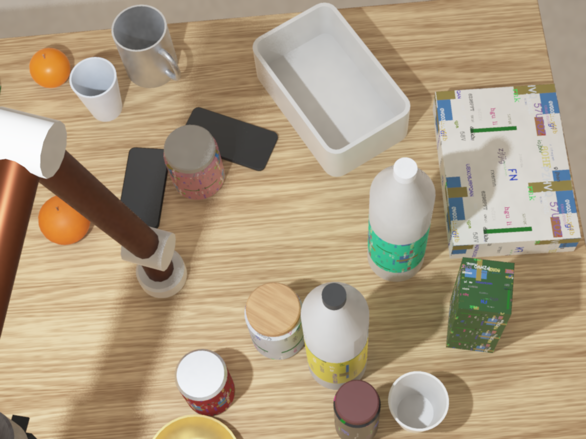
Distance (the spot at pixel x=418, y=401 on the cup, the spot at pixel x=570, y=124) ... 1.1 m
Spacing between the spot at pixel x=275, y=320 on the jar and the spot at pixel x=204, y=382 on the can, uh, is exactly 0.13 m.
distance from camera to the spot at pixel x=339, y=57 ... 1.72 m
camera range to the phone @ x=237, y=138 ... 1.66 m
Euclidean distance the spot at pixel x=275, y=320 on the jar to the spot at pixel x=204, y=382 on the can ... 0.13 m
